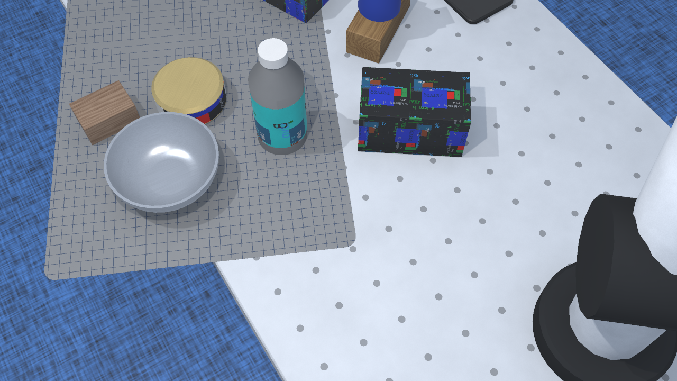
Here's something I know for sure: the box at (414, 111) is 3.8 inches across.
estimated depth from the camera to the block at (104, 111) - 26.1 inches
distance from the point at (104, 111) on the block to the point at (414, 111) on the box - 11.2 inches
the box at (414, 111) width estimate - 3.8 inches
